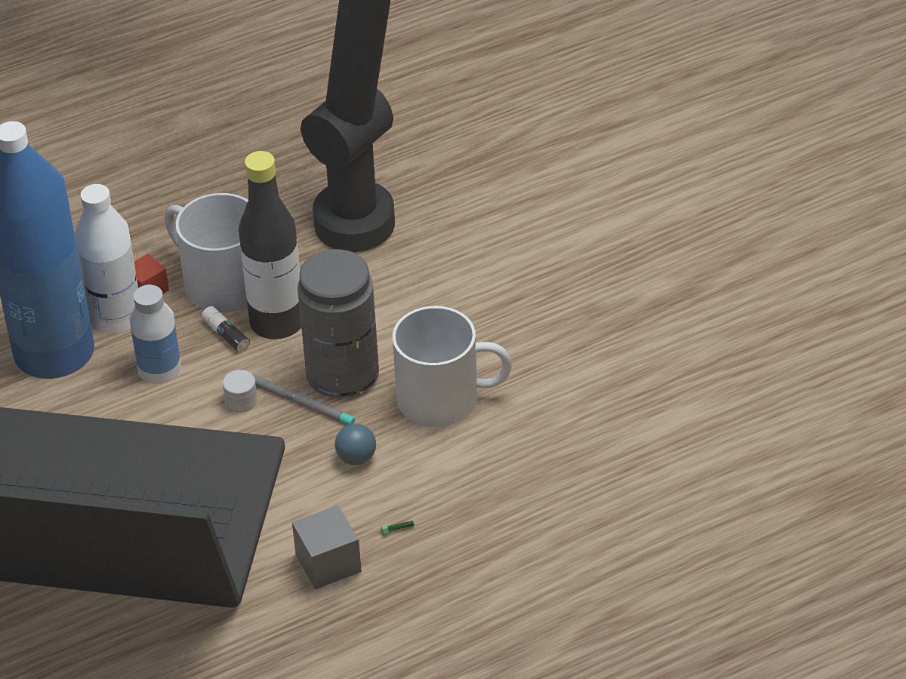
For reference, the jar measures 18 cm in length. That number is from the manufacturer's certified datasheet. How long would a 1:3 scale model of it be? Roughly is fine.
6 cm
